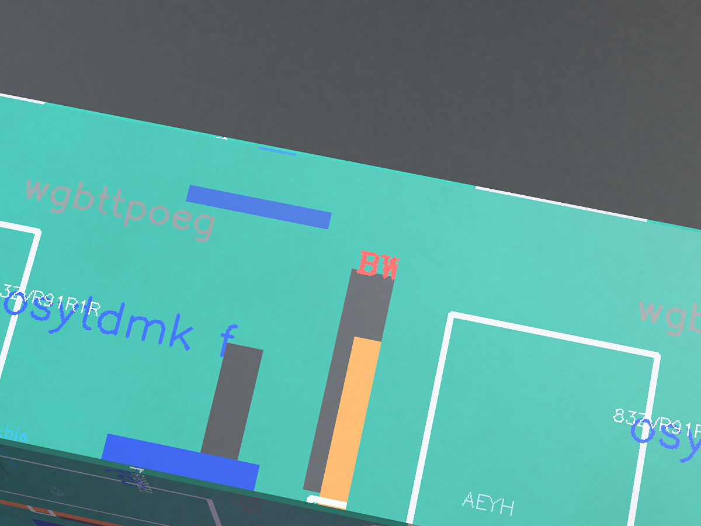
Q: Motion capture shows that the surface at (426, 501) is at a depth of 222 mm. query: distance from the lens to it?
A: 222 mm.
